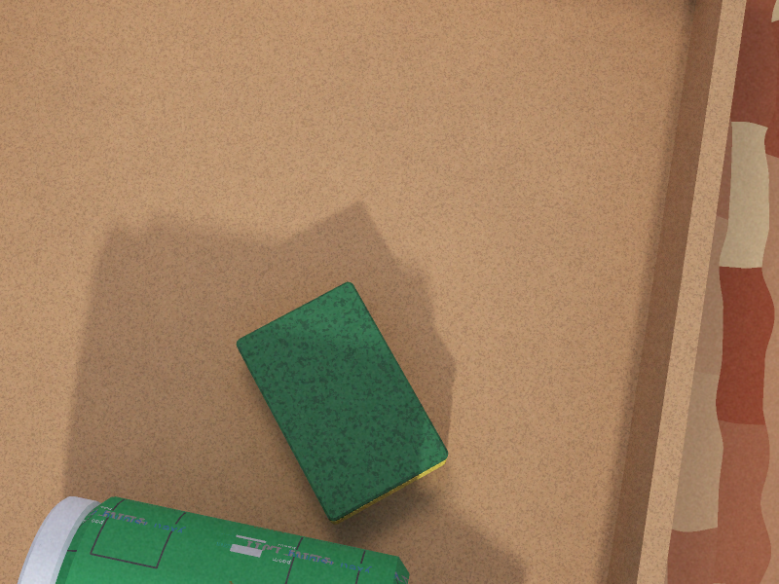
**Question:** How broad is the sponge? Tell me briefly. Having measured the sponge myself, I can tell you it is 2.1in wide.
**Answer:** 2.1in wide.

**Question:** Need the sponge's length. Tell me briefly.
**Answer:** It's 3.3in long.

